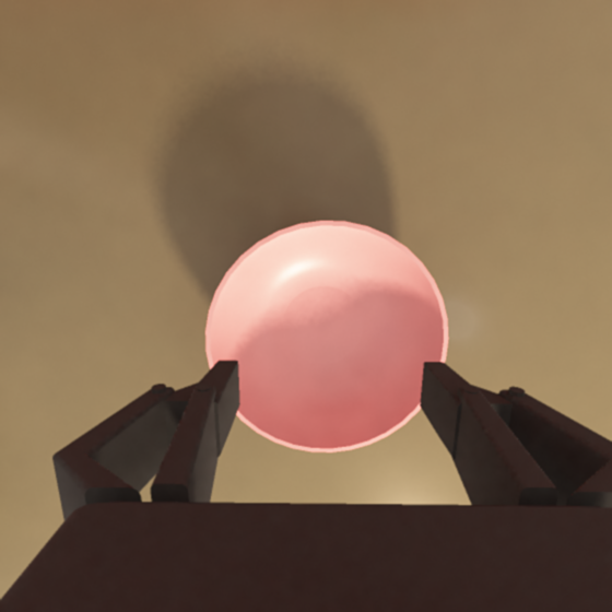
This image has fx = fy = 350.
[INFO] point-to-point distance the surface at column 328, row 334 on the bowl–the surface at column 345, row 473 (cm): 13
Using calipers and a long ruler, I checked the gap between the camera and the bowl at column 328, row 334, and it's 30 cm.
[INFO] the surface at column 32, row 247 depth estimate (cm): 28
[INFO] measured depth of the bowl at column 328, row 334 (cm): 30
